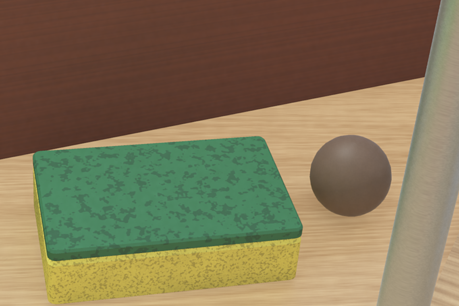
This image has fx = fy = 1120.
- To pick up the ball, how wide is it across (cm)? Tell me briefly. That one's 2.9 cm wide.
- 2.9 cm, going by the figure you gave.
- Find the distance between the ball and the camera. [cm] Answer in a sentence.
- That's 39.1 cm.
